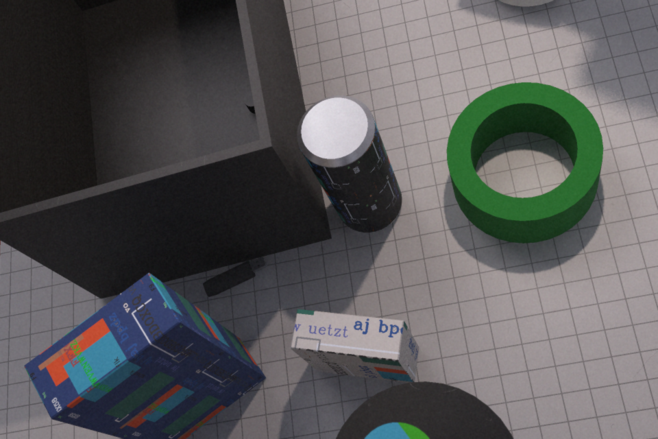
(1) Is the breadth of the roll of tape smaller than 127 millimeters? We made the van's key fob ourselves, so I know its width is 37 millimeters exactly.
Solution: Yes
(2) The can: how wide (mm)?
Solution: 50
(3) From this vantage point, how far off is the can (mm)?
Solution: 551
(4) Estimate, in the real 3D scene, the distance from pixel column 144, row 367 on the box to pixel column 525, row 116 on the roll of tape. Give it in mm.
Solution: 341
